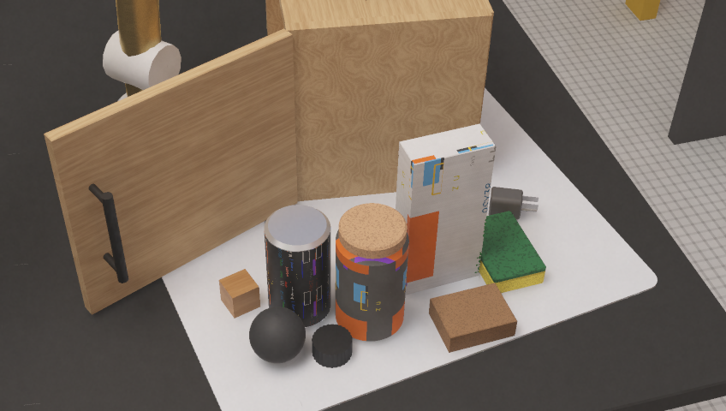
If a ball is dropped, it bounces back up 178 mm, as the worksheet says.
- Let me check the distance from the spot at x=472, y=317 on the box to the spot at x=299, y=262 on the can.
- 193 mm.
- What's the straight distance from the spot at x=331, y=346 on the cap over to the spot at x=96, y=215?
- 267 mm.
